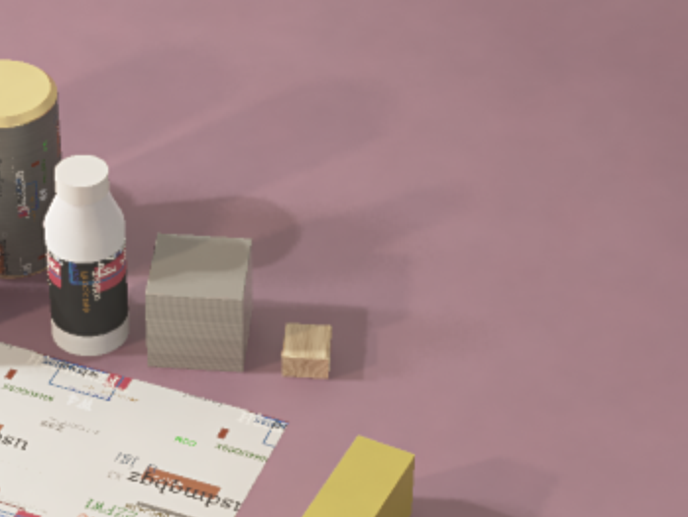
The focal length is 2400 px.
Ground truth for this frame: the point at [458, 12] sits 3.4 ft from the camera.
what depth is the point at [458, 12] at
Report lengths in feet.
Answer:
3.4 ft
